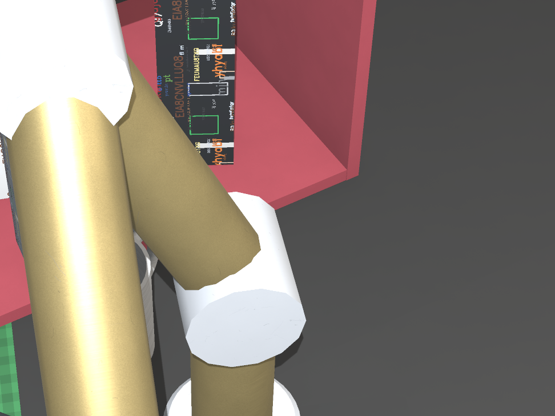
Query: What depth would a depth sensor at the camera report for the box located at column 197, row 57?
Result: 44.3 inches
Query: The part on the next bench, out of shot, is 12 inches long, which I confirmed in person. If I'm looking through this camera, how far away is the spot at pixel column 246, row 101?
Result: 50.1 inches
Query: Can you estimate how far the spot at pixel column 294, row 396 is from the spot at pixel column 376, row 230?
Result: 7.3 inches
